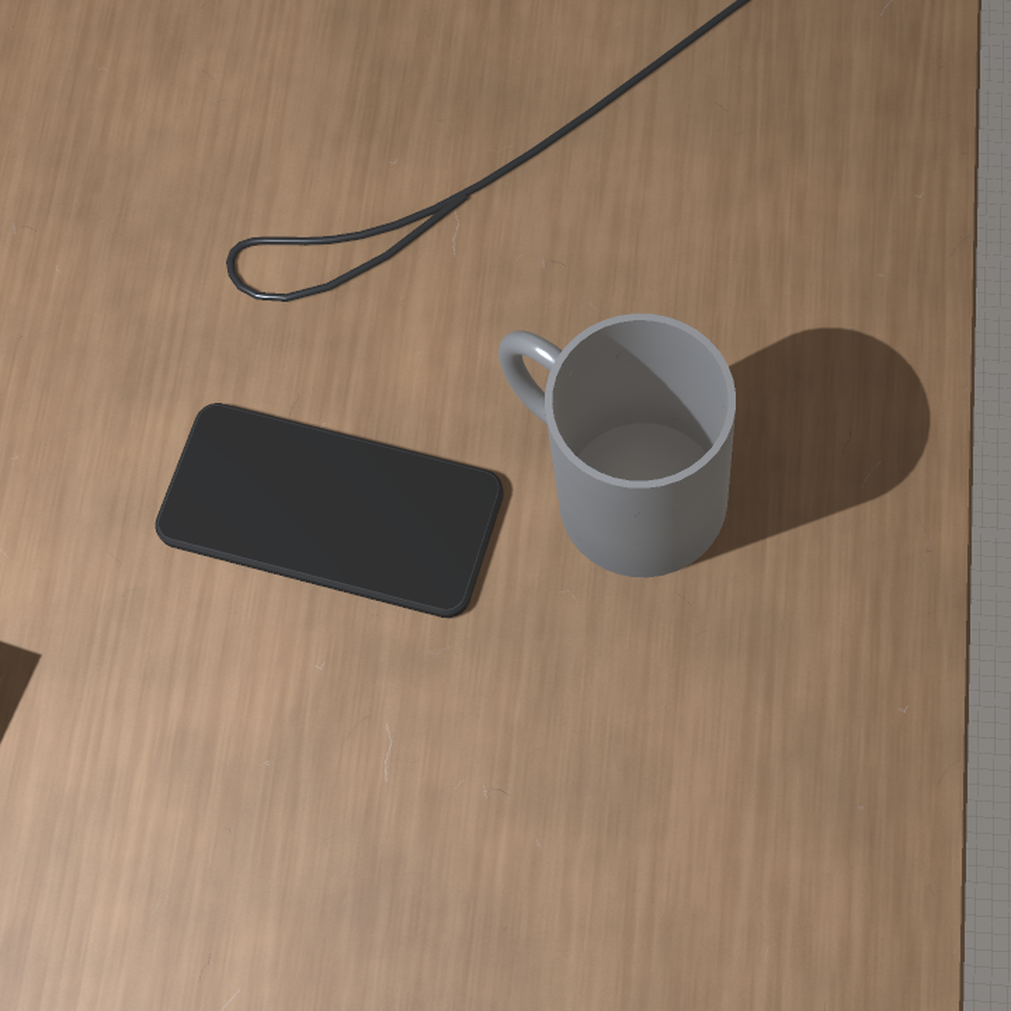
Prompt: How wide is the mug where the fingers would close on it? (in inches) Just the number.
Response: 3.1

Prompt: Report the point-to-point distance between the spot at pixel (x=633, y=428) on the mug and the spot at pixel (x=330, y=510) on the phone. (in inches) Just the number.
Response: 5.5

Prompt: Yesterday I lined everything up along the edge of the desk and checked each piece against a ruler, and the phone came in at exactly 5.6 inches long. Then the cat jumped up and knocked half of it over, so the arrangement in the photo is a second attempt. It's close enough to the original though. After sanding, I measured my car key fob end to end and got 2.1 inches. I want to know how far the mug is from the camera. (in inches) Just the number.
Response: 33

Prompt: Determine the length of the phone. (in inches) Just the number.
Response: 5.6

